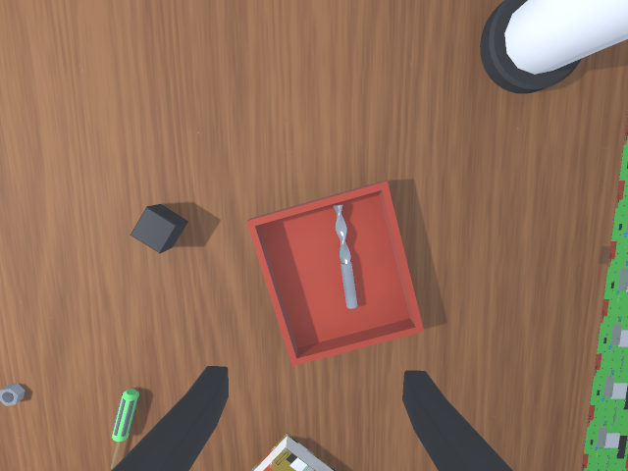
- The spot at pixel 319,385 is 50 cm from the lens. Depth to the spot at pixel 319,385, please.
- 50 cm.
